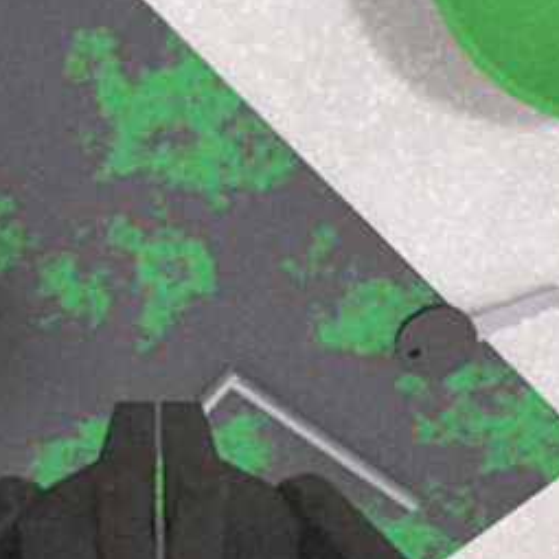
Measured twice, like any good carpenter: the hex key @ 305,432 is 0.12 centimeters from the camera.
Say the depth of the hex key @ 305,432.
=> 0.12 centimeters can't be right. It looks like about 26.1 centimeters.
